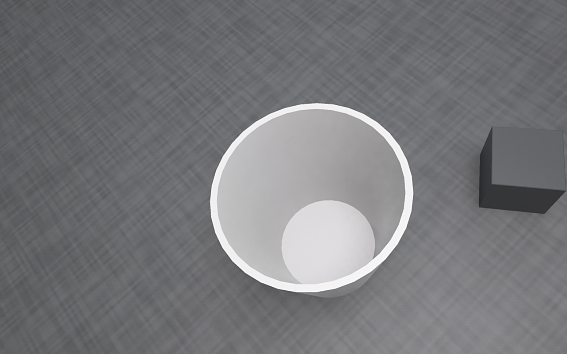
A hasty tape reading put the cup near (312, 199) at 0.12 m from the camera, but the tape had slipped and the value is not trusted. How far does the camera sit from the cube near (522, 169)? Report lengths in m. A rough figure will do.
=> Estimated at 0.24 m.
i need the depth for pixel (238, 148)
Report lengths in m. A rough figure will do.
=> Estimated at 0.21 m.
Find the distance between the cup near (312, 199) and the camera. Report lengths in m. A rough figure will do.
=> 0.28 m from the camera.
